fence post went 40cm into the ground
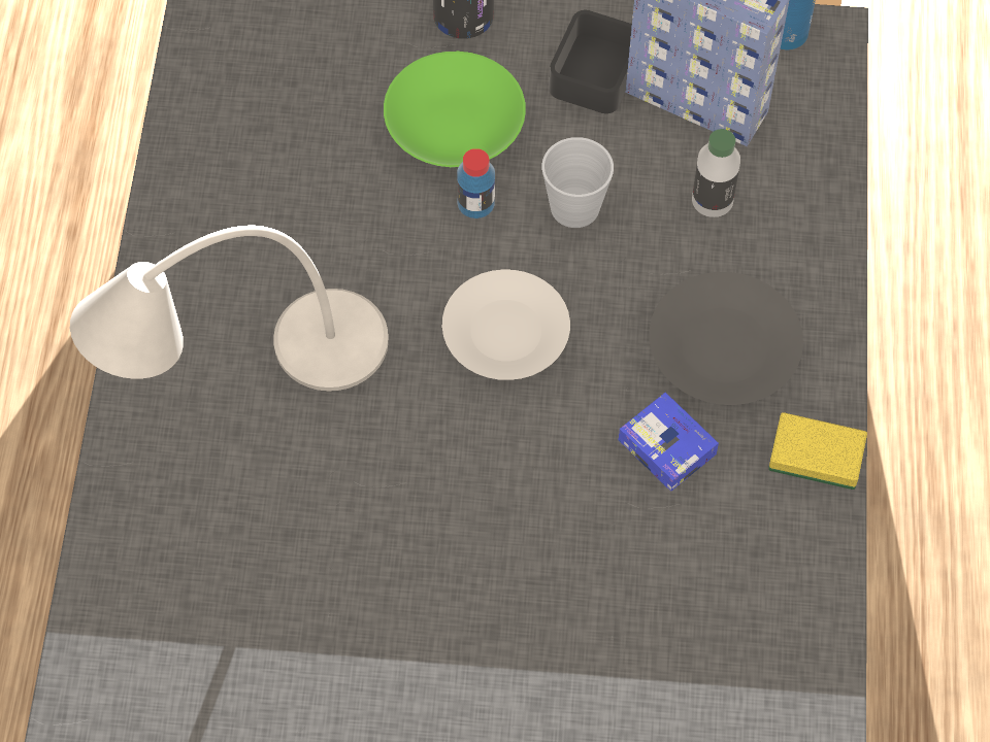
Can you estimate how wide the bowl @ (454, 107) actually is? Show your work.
Depth ≈ 270.3 cm
Edge pixels: (384, 109), (525, 109)
Span in pixels = 525 - 384 = 141 px
Focal length ≈ 2280 px
Actual span = depth * span in pixels / focal length = 270.3 * 141 / 2280 = 16.7 cm
